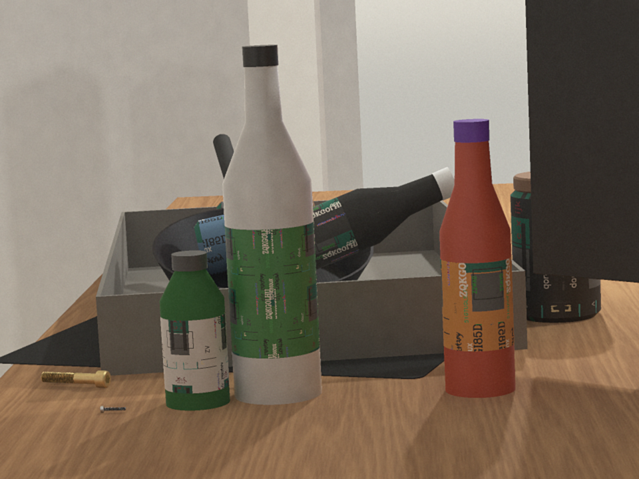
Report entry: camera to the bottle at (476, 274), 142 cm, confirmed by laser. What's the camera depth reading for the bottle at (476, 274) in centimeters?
142
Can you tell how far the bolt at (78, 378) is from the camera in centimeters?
154
